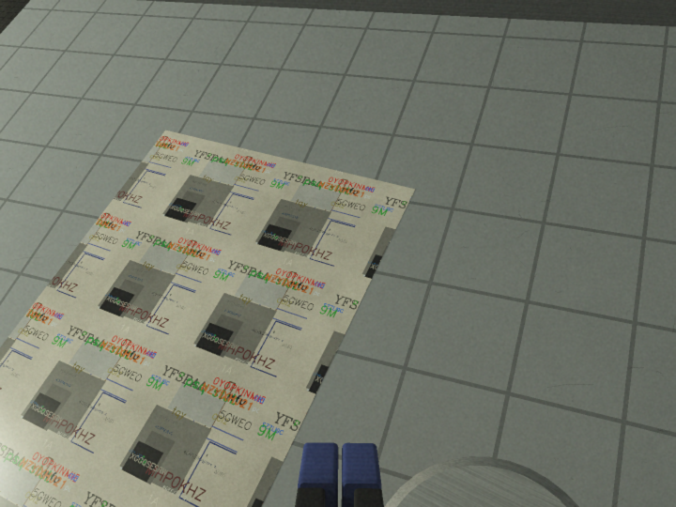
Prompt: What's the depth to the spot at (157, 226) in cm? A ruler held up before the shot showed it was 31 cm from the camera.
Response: 31

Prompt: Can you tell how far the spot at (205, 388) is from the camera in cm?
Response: 26

